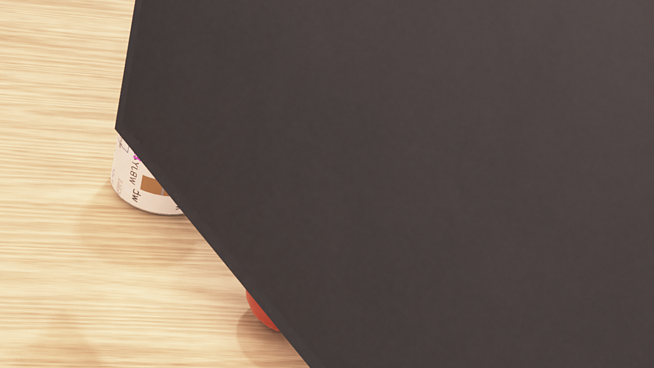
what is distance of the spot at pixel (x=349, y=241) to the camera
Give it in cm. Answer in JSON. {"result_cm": 74.5}
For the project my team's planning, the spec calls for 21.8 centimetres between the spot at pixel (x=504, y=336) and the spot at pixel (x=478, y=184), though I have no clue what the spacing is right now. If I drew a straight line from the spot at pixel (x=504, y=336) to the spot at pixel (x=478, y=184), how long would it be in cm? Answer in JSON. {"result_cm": 6.8}
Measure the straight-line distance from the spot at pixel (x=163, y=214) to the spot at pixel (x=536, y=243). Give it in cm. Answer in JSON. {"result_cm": 46.8}
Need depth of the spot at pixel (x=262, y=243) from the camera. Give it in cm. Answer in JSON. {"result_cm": 81.6}
